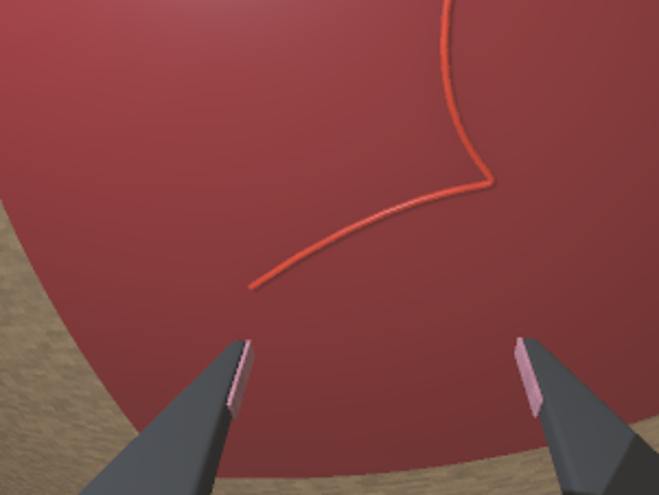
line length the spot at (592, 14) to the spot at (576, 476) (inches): 12.7
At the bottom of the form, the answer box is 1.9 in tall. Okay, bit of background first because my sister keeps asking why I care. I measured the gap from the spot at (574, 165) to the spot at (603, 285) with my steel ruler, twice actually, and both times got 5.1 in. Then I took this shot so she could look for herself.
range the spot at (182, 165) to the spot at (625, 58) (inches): 14
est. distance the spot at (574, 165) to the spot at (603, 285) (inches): 5.1
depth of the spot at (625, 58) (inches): 10.7
